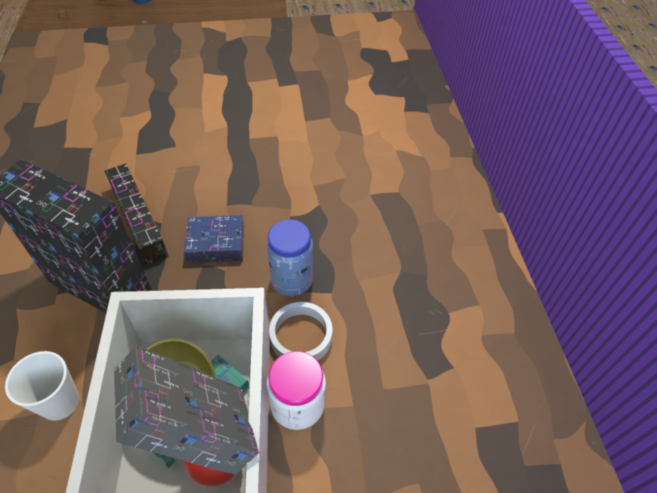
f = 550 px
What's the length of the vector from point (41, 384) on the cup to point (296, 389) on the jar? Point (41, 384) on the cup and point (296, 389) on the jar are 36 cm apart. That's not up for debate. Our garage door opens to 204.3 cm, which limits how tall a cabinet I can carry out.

36 cm.

